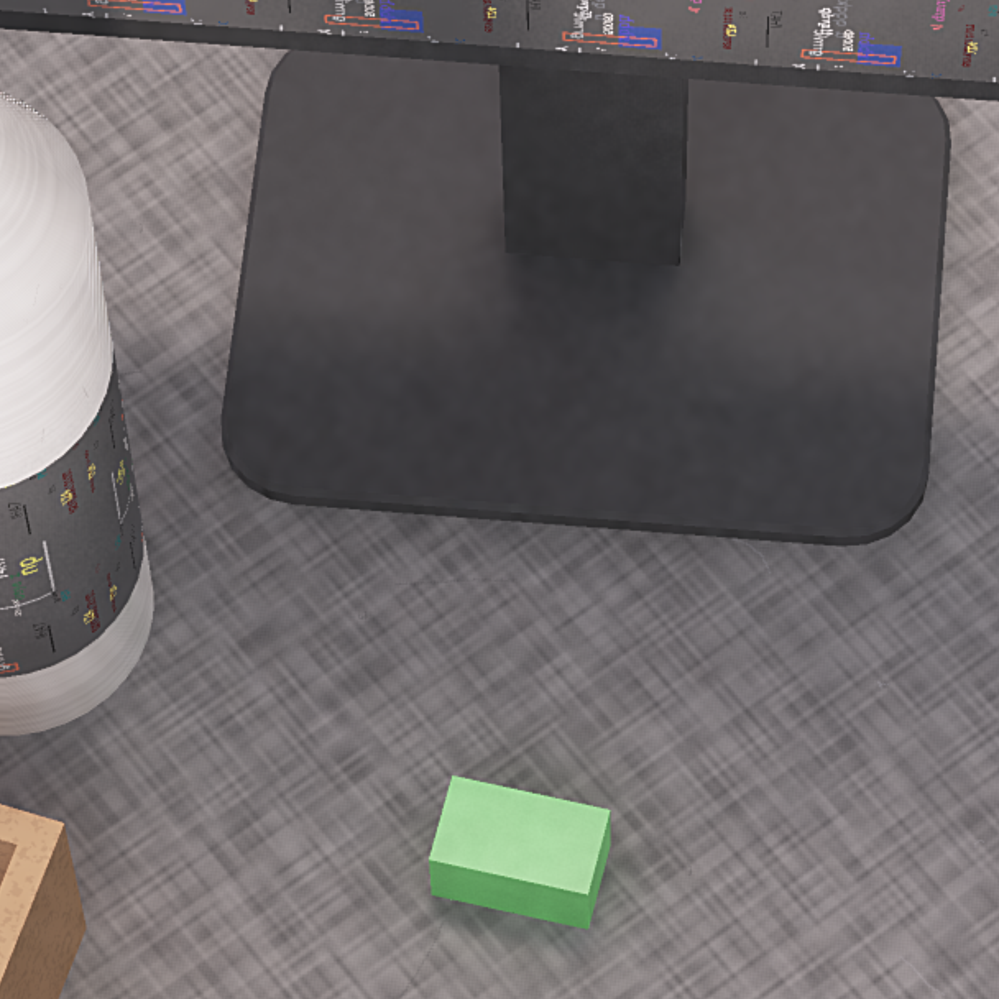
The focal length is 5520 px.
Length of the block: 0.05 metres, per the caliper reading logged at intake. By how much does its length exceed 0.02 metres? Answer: 0.03 metres
